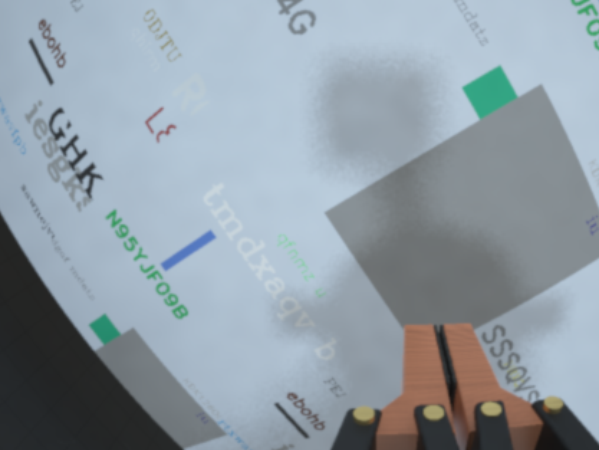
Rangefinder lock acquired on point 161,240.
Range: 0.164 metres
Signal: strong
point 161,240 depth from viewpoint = 0.164 metres
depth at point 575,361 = 0.148 metres
